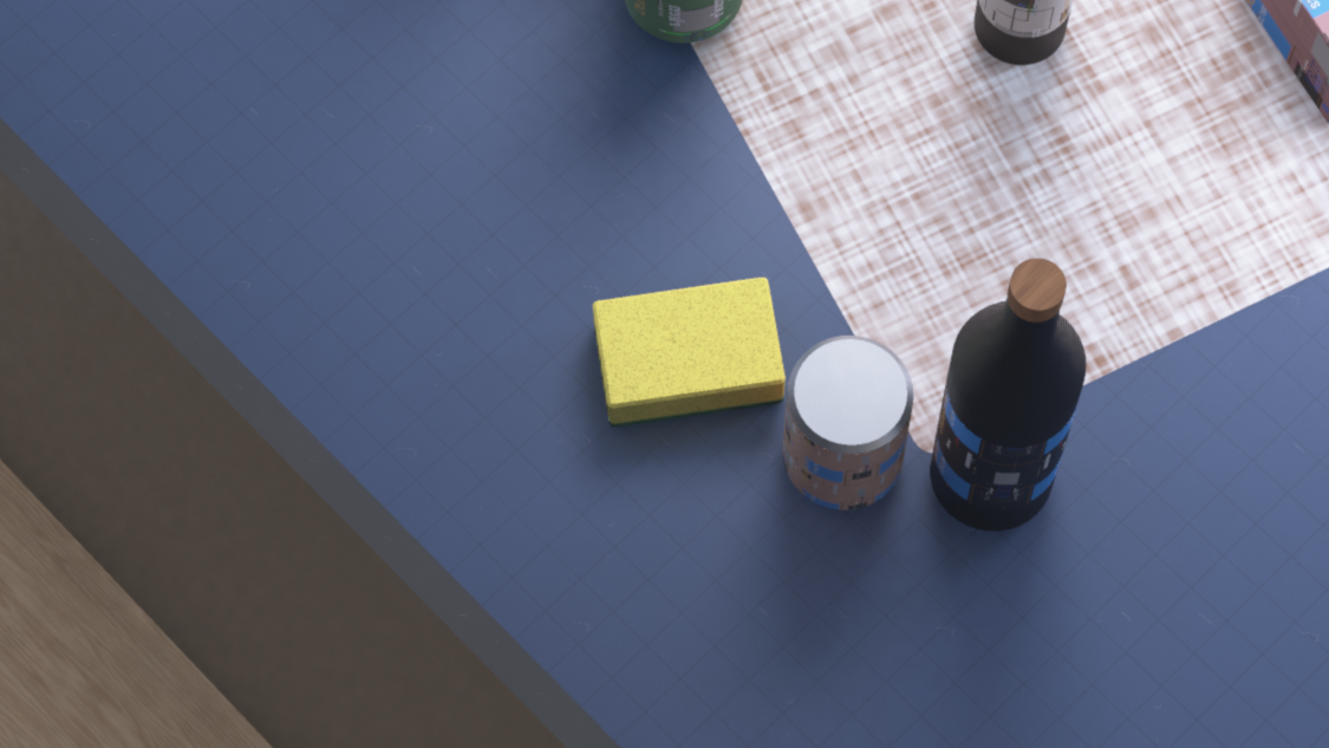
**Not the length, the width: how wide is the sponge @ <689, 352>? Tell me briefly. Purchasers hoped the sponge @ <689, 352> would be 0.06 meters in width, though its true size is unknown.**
Looks like 0.08 meters.

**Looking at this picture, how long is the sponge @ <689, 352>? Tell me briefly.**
About 0.11 meters, I think.

